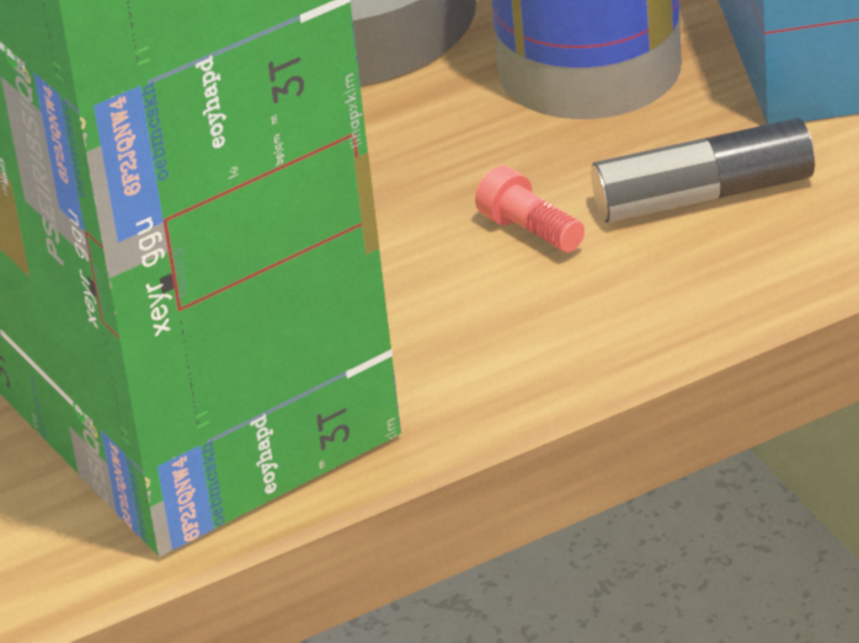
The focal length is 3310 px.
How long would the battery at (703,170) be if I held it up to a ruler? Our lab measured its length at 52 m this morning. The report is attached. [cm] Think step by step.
52 m can't be right, so I'll go by the picture.
Distance ≈ 75.7 cm
Endpoints: (593, 194), (812, 145)
Size in pixels = √((812 − 593)² + (194 − 145)²) = 224 px
Real size = distance × size in pixels ÷ focal length = 75.7 × 224 ÷ 3310 = 5.1 cm
